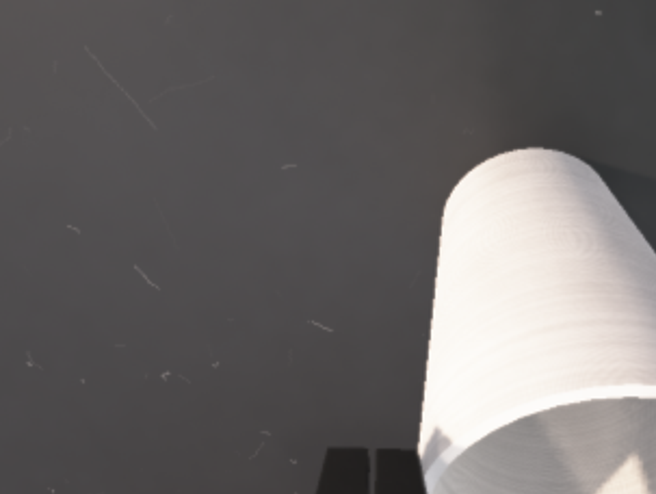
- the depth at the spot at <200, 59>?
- roughly 21.8 cm
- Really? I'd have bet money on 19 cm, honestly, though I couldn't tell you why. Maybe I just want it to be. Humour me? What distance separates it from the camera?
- roughly 21.8 cm
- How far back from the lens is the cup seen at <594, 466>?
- roughly 19.7 cm
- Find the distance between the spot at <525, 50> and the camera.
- roughly 20.9 cm
